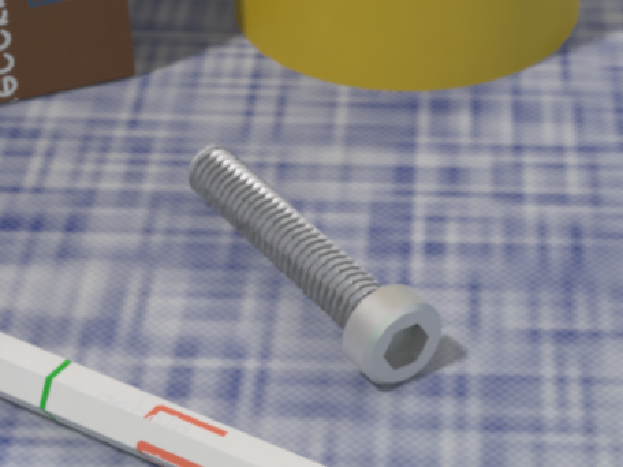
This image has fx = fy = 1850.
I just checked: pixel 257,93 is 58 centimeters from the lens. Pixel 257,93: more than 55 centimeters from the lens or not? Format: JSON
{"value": true}

